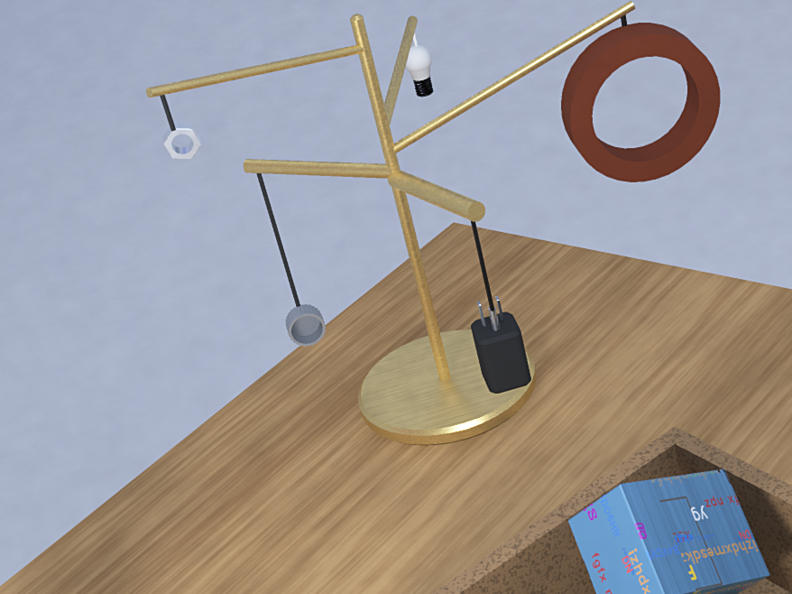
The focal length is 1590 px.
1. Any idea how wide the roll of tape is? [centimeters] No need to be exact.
That'd be about 11 centimeters.
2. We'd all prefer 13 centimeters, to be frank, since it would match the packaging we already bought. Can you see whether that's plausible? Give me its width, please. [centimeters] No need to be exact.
Roughly 11 centimeters.
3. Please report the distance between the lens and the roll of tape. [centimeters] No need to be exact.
The roll of tape sits about 111 centimeters away.
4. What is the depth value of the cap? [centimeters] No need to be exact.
That's 120 centimeters.
